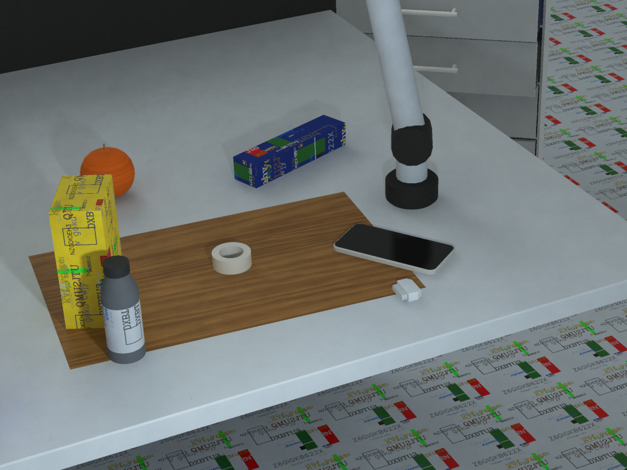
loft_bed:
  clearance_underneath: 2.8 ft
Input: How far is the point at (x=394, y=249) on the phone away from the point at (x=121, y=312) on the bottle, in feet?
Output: 1.3
